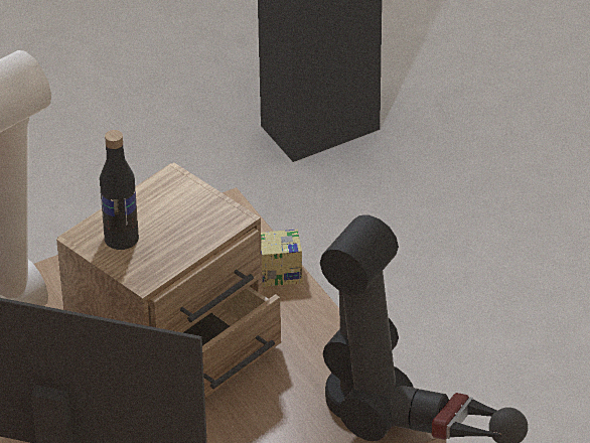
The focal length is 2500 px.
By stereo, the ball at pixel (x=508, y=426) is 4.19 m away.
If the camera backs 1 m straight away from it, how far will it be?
5.19 m

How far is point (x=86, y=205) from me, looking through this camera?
6.05 m

